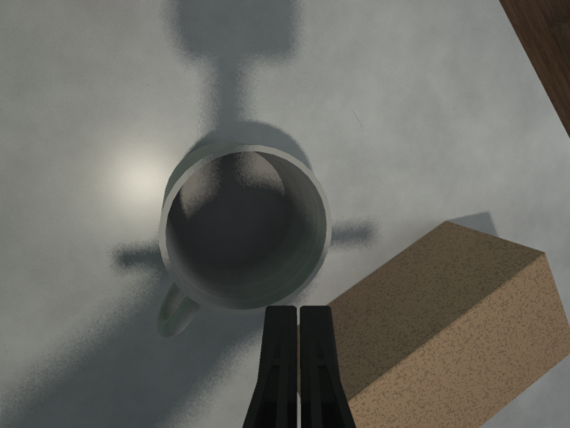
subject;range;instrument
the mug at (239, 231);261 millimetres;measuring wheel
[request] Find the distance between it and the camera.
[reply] 261 millimetres.
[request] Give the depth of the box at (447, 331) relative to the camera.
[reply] ~219 millimetres.
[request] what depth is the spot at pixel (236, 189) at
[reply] ~254 millimetres.
